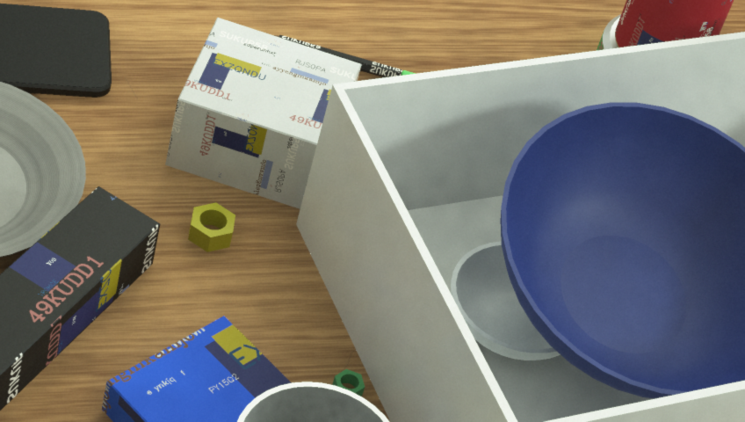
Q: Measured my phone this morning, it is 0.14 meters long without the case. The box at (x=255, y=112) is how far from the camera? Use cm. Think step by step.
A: Physical span ≈ 8.7 cm
Edges: (183, 88), (319, 132)
Span in pixels = √((319 − 183)² + (132 − 88)²) = 143 px
Focal length ≈ 2110 px
Depth = focal length × physical span / span in pixels = 2110 × 8.7 / 143 = 128.4 cm
